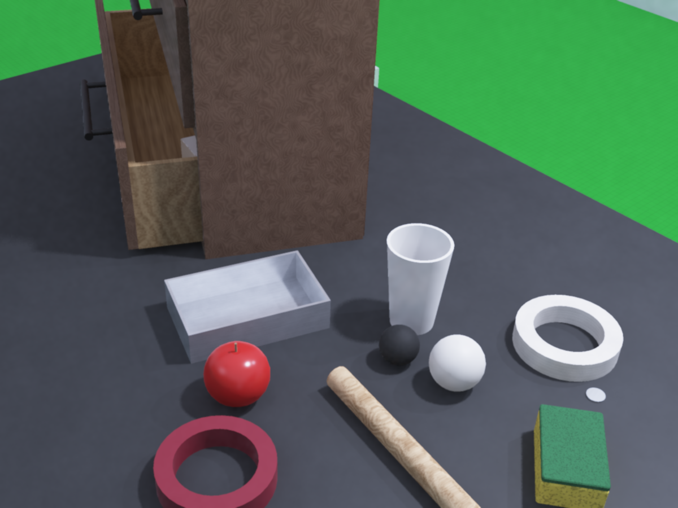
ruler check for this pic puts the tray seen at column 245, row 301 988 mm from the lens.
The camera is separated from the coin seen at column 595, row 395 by 889 mm.
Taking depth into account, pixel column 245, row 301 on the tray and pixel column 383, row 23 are 3323 mm apart.
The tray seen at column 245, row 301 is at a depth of 988 mm.
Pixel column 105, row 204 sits 1143 mm from the camera.
